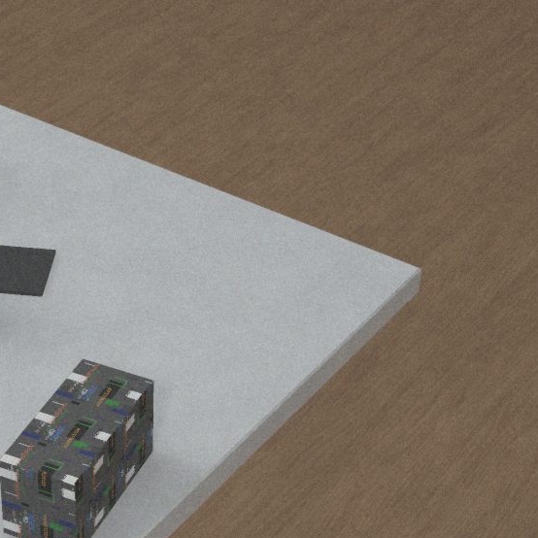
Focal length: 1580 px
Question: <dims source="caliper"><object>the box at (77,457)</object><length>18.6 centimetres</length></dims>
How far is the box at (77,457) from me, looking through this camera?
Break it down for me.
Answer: Physical span ≈ 18.6 cm (from the question)
Edges: (17, 537), (133, 374)
Span in pixels = √((133 - 17)² + (537 - 374)²) = 200 px
Distance from the camera = focal length · physical span / span in pixels = 1580 · 18.6 / 200 = 146.9 cm
